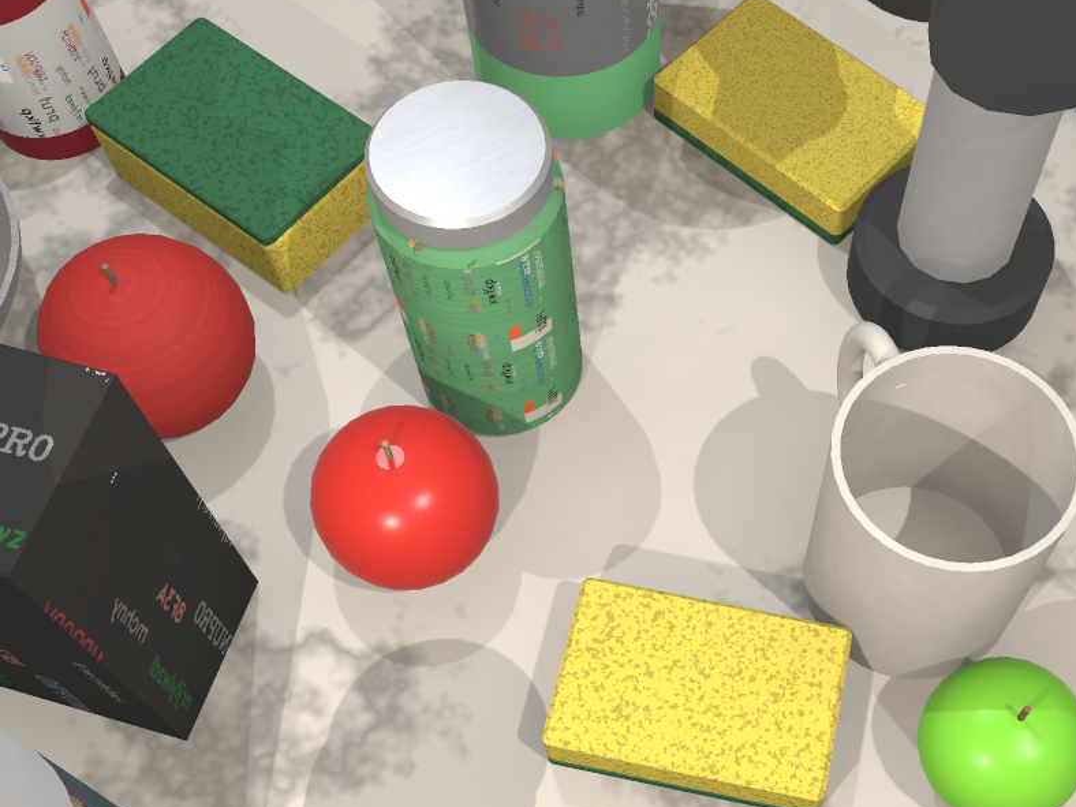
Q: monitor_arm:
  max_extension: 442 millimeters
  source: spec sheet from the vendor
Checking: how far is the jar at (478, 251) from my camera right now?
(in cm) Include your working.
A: True size ≈ 6.5 cm
Endpoints: (392, 284), (568, 230)
Apparent size = √((568 - 392)² + (284 - 230)²) = 184 px
Focal length ≈ 1390 px
Depth = focal length × true size / apparent size = 1390 × 6.5 / 184 = 49.1 cm
